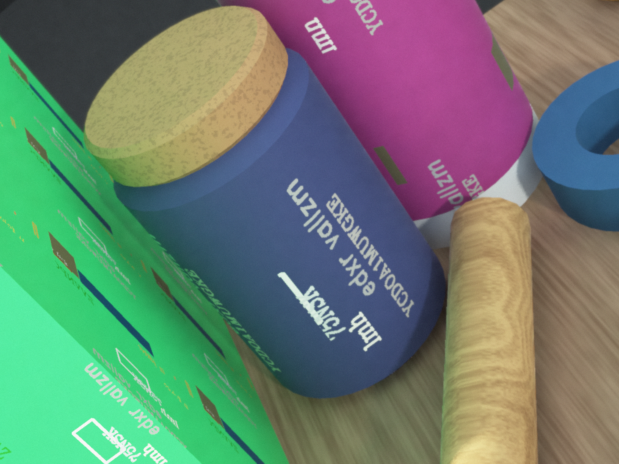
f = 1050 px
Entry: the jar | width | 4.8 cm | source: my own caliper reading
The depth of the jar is 21 cm.
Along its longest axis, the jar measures 9.4 cm.
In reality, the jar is 4.8 cm wide.
